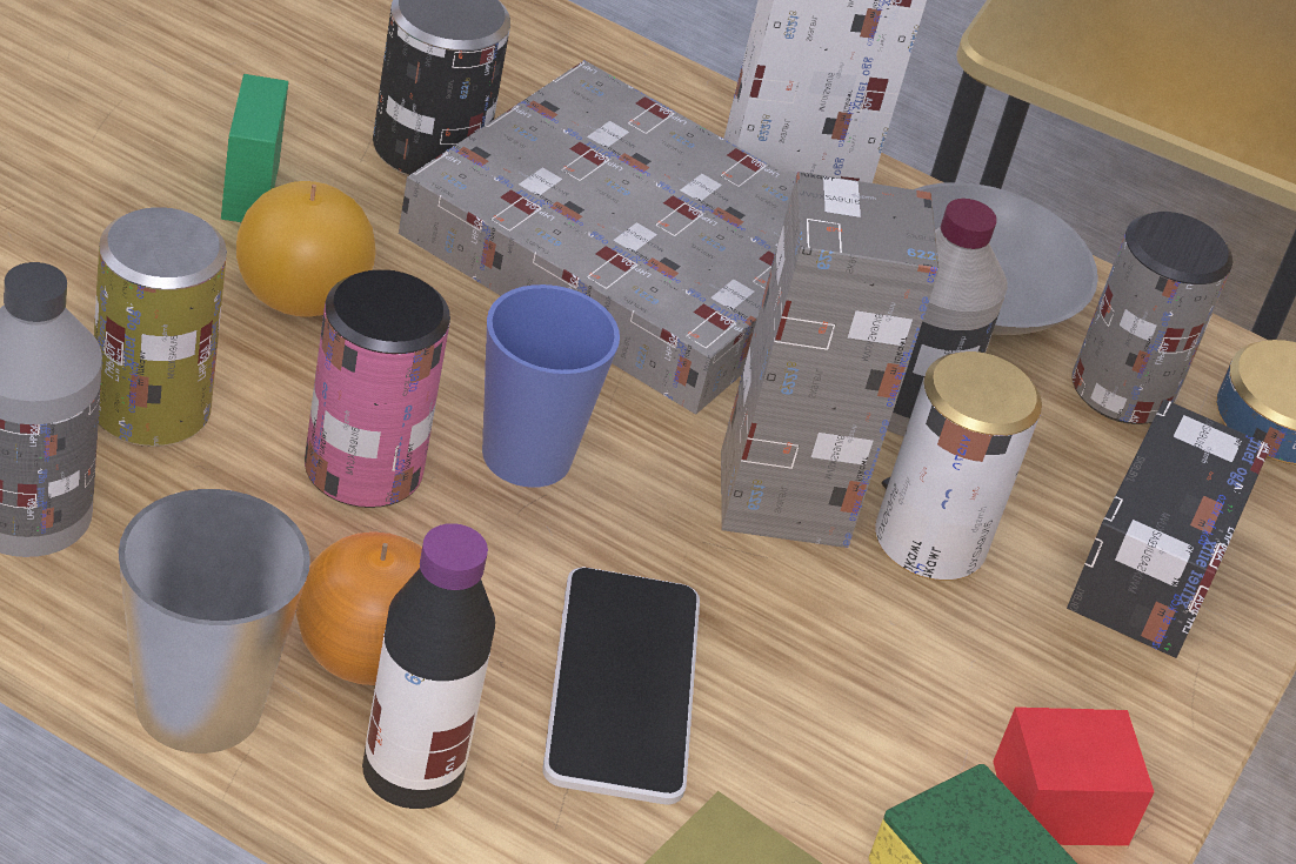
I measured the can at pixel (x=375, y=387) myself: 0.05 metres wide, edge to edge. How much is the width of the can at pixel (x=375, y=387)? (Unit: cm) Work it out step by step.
Real span ≈ 5.0 cm (from the question)
No estimate is needed, so the answer is 5.0 cm.
